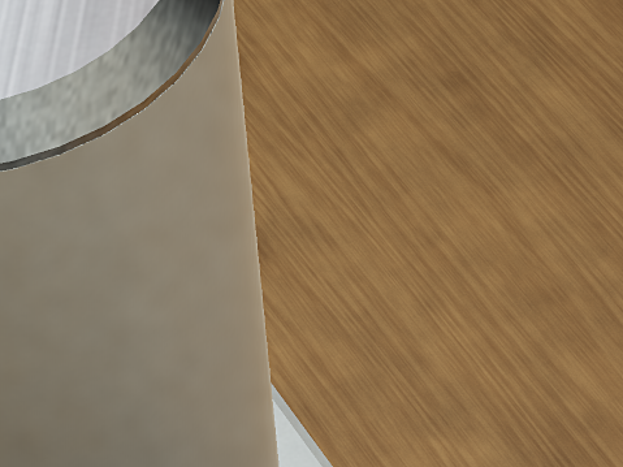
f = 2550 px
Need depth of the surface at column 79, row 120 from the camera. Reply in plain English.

232 millimetres or so.

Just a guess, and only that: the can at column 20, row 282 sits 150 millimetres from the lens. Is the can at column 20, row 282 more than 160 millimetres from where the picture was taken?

Yes

